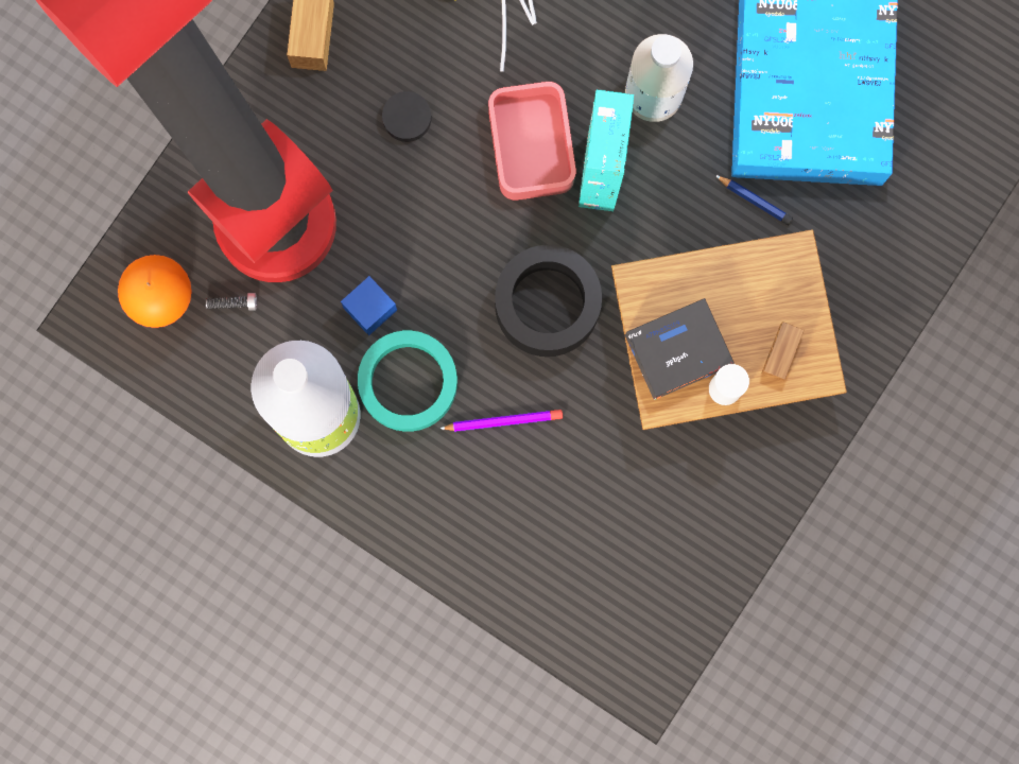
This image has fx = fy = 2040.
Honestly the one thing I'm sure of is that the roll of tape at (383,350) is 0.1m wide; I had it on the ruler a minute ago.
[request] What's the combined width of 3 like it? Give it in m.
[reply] 0.3
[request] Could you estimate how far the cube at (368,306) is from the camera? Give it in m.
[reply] 2.06
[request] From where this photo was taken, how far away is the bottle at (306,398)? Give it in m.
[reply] 1.82
